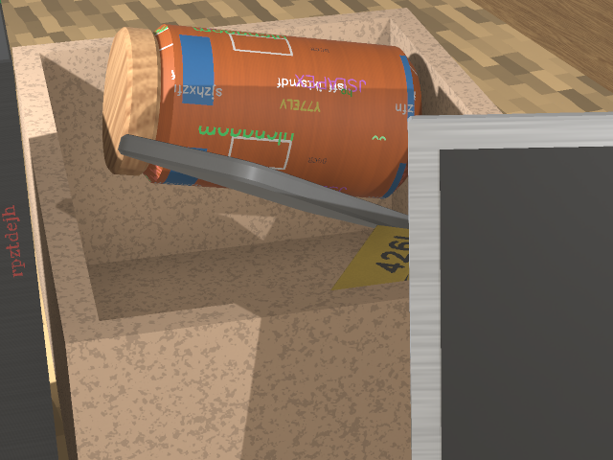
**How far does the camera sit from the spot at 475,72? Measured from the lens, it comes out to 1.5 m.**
1.5 m

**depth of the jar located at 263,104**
around 0.998 m

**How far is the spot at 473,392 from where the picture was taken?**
around 0.682 m

